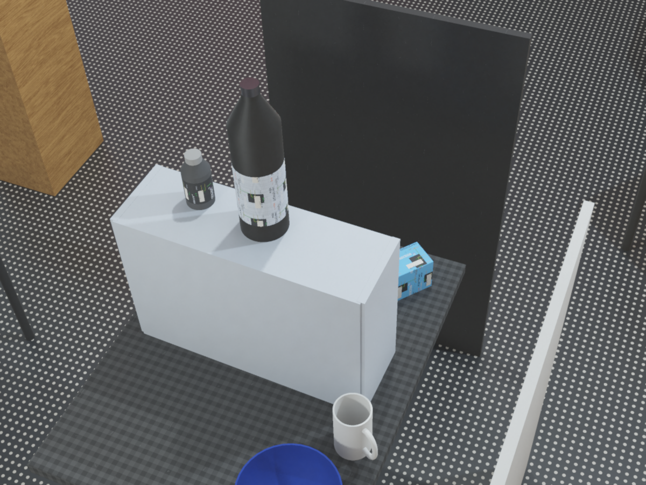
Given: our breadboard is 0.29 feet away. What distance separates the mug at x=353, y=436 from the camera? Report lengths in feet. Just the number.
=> 5.3
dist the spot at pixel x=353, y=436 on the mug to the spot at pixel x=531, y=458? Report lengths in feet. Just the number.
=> 3.4
